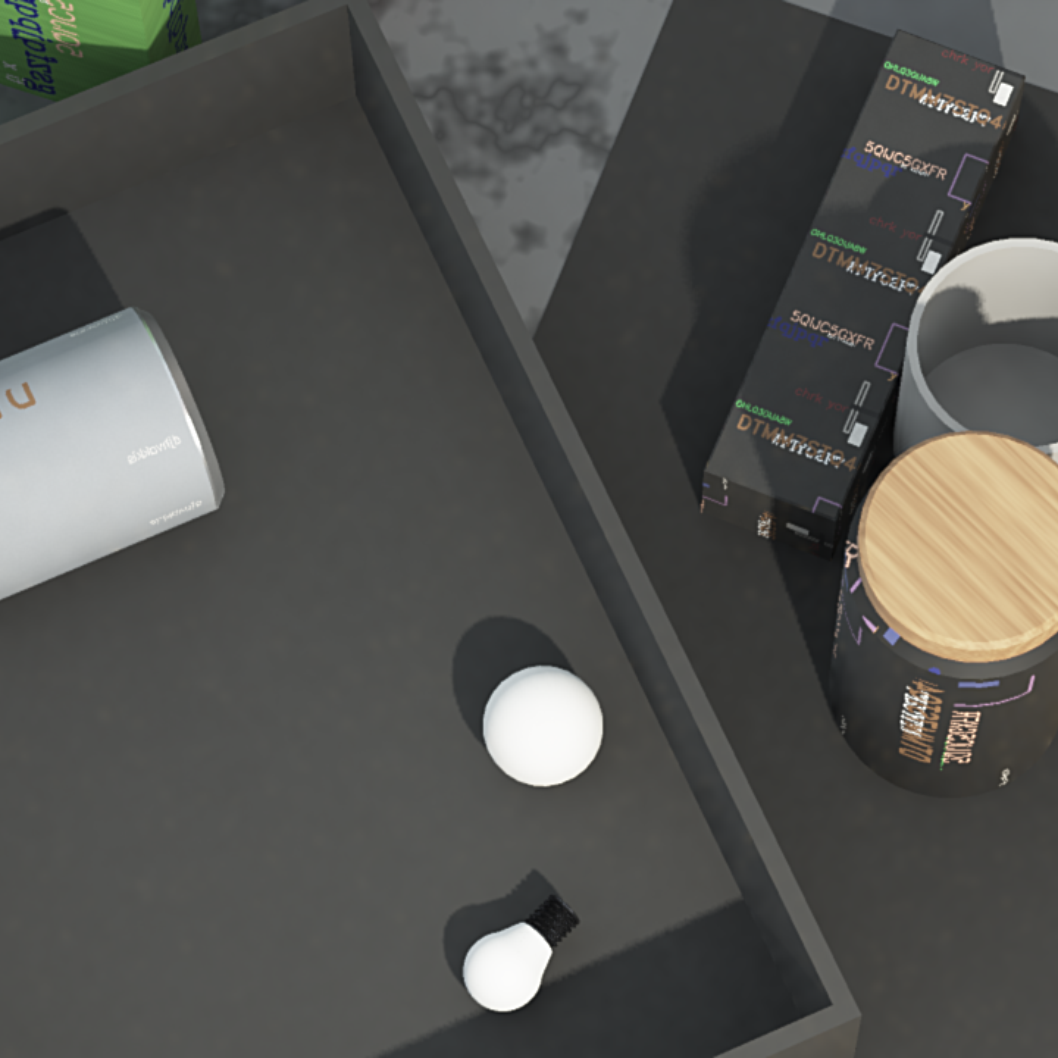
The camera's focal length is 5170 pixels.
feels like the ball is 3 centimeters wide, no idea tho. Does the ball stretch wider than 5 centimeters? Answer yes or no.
no

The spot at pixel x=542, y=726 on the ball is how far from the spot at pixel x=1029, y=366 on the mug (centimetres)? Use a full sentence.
In the real scene, the spot at pixel x=1029, y=366 on the mug and the spot at pixel x=542, y=726 on the ball are separated by 22 centimeters, point to point.

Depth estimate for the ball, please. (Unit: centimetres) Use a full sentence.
The ball has a depth from the camera of 170 centimeters.

